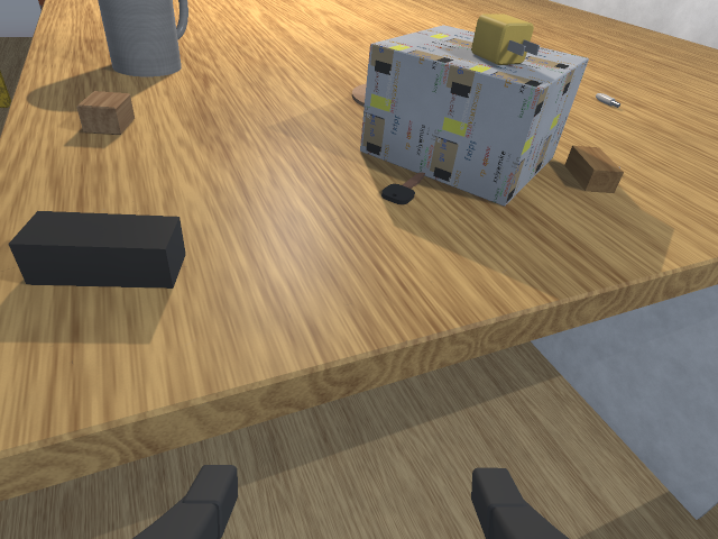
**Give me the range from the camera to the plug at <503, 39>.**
32.5 cm

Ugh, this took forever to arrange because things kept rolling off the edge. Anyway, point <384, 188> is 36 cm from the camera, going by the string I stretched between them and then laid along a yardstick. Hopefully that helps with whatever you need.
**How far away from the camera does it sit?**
36 cm

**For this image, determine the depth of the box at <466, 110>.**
33.6 cm

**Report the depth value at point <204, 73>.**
53.5 cm

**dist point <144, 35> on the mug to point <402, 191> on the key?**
33.8 cm

